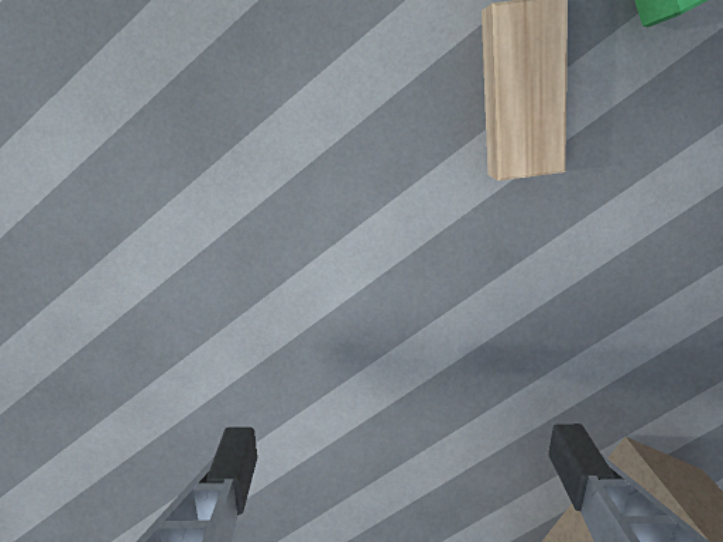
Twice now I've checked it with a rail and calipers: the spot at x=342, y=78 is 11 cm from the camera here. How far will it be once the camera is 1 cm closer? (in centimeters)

10 cm

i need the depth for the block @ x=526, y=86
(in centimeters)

10 cm

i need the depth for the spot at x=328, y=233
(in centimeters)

12 cm

